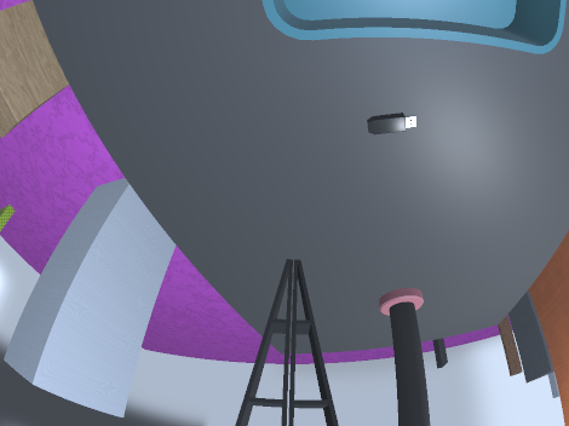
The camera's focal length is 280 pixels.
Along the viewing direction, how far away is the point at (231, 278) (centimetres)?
49.2
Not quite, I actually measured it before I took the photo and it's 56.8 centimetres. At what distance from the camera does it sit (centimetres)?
56.8
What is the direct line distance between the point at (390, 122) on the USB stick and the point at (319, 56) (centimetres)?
10.6
